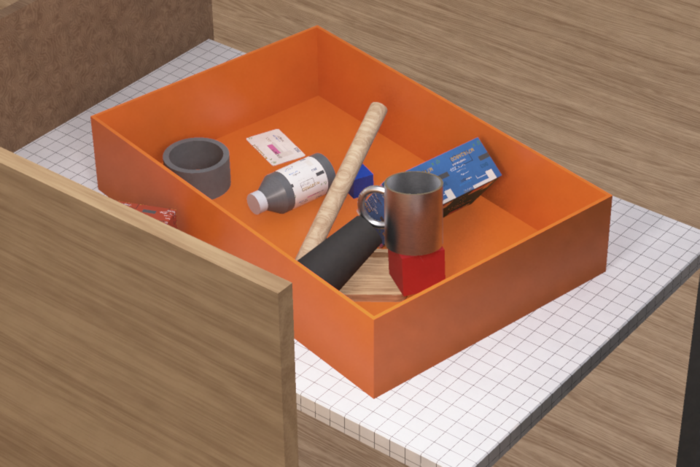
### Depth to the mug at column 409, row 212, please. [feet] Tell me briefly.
Around 7.4 ft.

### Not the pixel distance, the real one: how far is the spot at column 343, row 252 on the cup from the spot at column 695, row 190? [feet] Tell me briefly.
They're about 7 ft apart.

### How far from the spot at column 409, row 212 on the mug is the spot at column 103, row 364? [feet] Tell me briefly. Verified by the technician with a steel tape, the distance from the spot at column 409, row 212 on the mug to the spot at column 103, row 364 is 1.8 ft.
Straight line: 1.8 ft.

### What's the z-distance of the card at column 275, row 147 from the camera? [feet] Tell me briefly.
It's 8.6 ft away.

